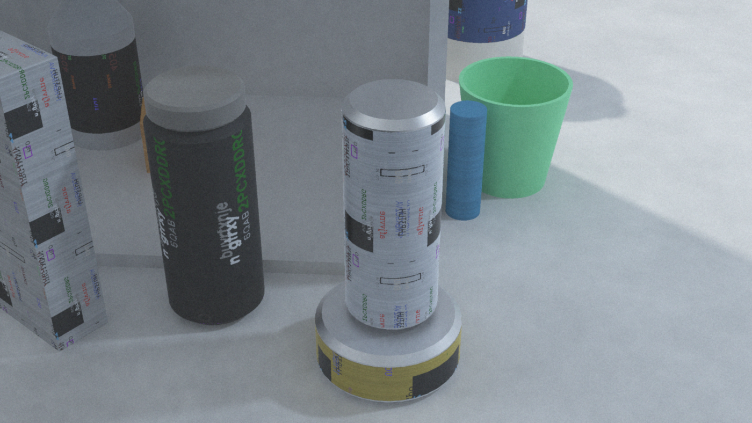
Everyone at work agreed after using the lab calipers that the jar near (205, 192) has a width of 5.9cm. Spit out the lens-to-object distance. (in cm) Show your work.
True size = 5.9 cm (as stated)
Endpoints: (154, 199), (257, 191)
Size in the image = sqrt((257 - 154)^2 + (199 - 191)^2) = 103 px
Focal length: about 1000 px
Depth = focal length * true size / size in the image = 1000 * 5.9 / 103 = 57.3 cm
